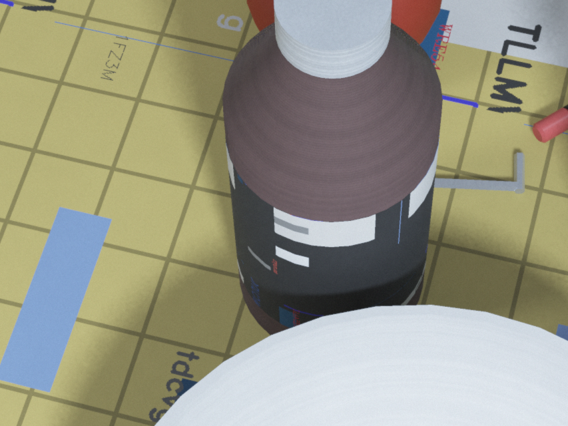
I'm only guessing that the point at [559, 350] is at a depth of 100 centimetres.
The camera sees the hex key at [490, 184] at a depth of 60 centimetres.
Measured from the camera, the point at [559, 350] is 51.4 centimetres away.
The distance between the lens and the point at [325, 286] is 53 centimetres.
